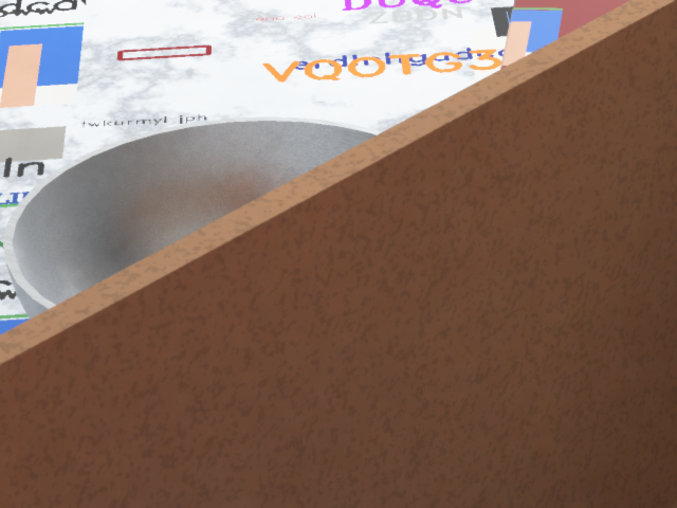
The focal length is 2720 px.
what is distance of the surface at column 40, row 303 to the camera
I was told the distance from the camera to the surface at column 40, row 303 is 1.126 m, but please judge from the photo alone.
0.835 m
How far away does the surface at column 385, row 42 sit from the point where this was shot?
1.131 m
